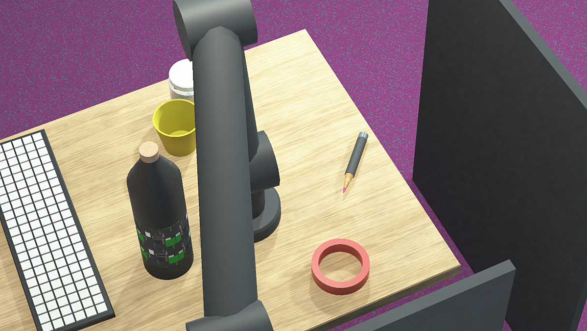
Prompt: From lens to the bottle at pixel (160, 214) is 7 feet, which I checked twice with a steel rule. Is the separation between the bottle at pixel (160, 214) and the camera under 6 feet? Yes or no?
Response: No.

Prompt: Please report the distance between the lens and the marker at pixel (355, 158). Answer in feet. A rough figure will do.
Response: The depth is 8 feet.

